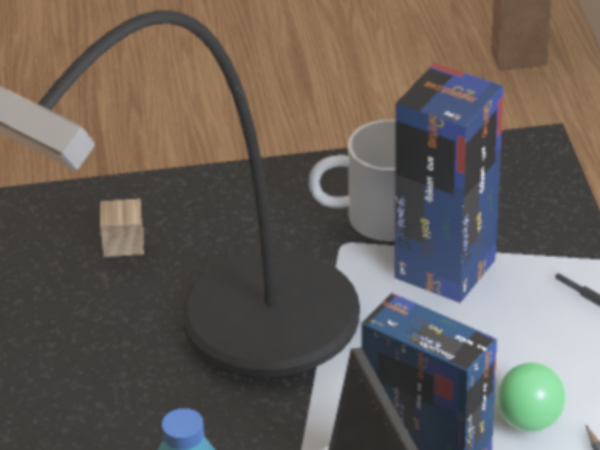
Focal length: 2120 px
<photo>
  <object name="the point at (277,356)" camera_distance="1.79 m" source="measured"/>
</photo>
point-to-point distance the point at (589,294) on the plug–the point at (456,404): 0.33 m
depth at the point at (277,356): 1.79 m
